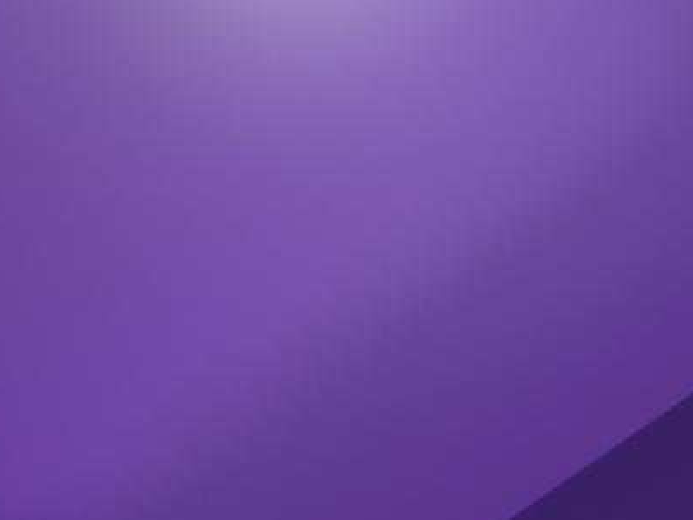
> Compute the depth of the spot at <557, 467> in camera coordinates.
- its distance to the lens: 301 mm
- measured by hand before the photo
301 mm
